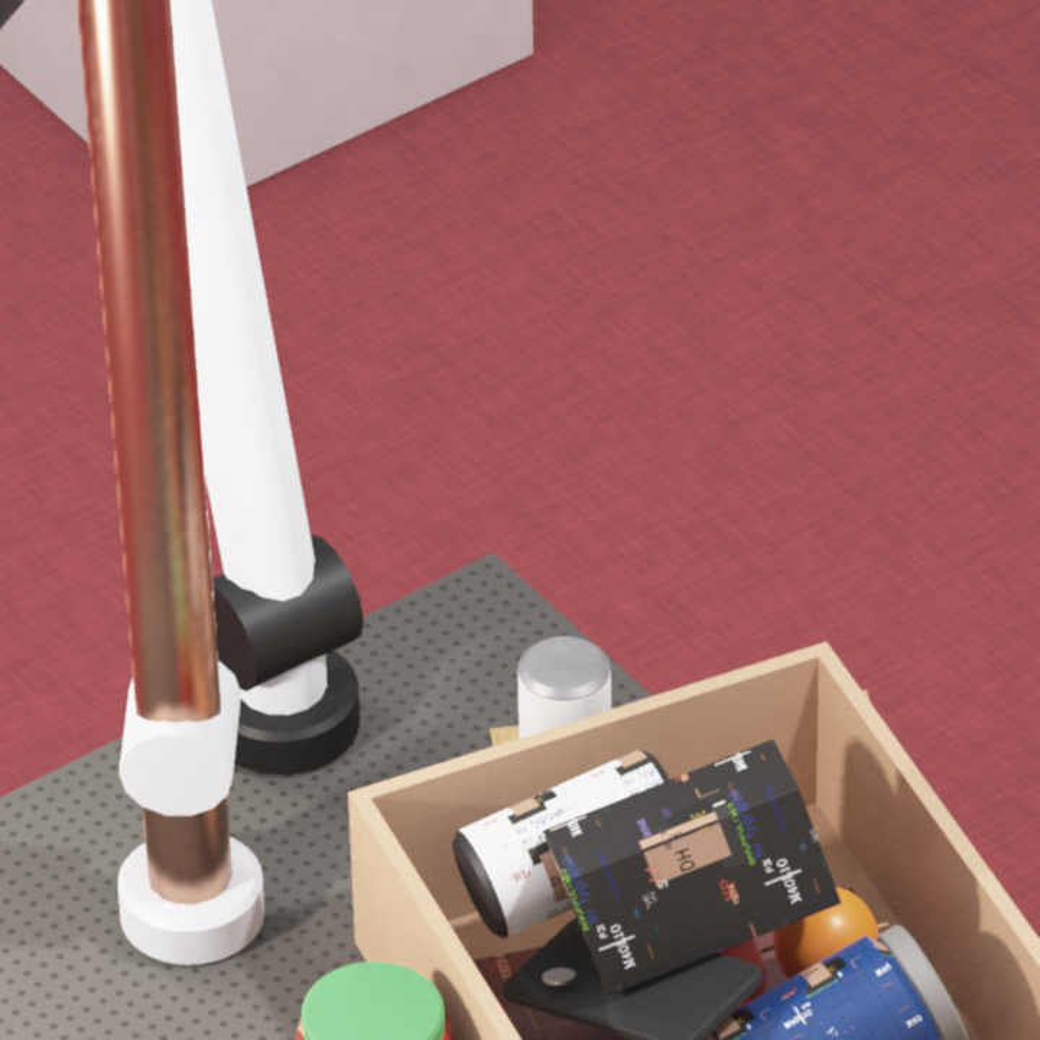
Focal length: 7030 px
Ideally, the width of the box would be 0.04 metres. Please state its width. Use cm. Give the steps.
Distance ~ 387.0 cm
Endpoints: (576, 912), (809, 820)
Span in pixels = sqrt((809 - 576)**2 + (912 - 820)**2) = 251 px
True span = distance * span in pixels / focal length = 387.0 * 251 / 7030 = 13.8 cm
